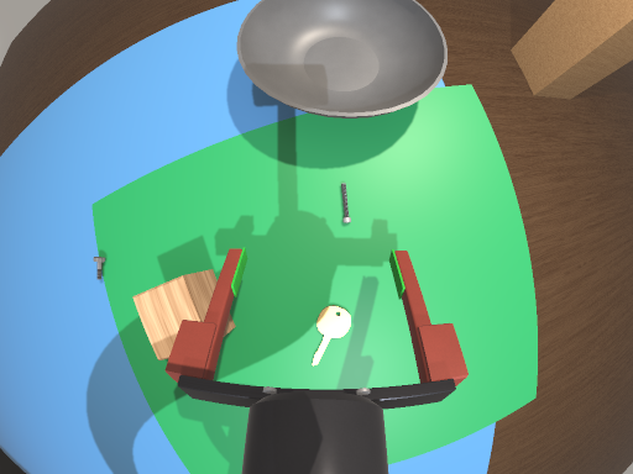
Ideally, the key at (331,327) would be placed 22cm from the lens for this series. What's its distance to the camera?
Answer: Roughly 21cm from the viewpoint.
